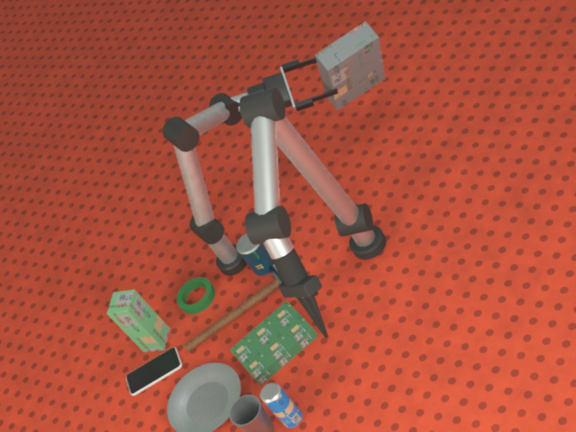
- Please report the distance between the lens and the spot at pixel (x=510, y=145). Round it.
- About 3 m
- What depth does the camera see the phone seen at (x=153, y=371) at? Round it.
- About 3 m
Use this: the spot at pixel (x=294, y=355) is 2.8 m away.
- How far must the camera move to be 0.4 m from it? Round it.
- 2.4 m
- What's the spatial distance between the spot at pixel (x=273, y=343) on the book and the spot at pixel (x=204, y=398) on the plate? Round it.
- About 0.2 m
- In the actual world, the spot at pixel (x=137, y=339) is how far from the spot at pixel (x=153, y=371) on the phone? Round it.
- About 0.1 m
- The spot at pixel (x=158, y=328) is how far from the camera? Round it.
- About 3 m
